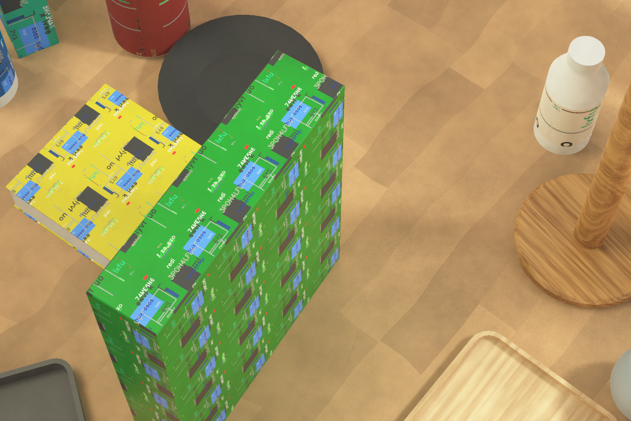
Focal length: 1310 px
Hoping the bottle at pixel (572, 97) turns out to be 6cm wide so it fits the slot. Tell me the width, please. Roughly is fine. 5cm
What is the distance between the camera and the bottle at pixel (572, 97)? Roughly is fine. 111cm
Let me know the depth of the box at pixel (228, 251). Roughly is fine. 86cm
